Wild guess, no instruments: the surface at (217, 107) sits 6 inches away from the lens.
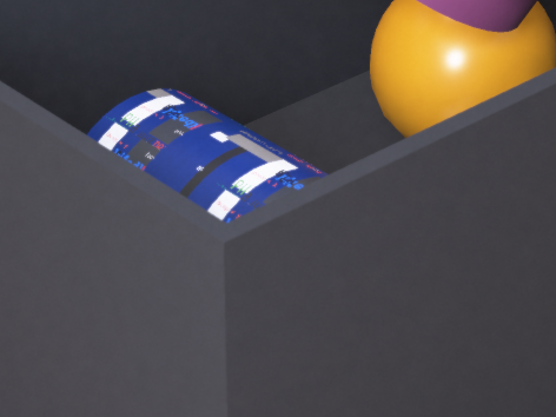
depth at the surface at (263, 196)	22 inches
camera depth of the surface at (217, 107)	28 inches
